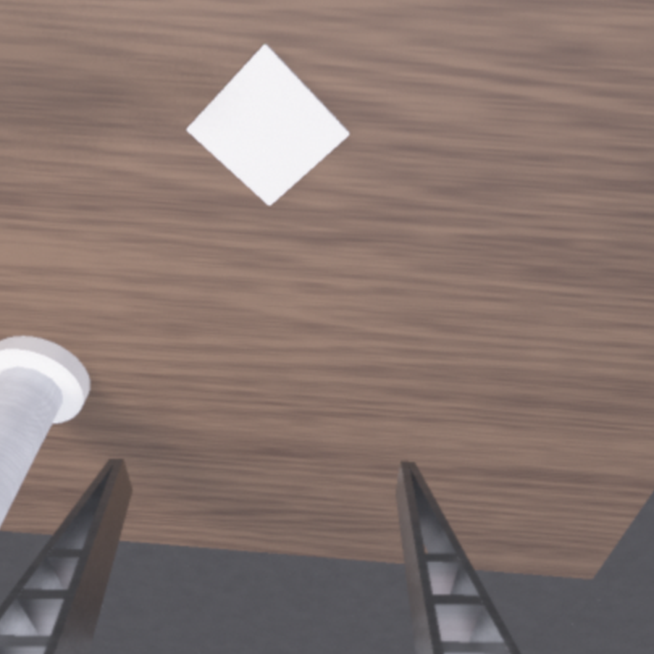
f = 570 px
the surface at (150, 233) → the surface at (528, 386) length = 0.33 m
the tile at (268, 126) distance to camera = 0.35 m
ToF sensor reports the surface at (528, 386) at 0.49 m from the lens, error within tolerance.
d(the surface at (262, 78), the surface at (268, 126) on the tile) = 0.03 m
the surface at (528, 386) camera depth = 0.49 m
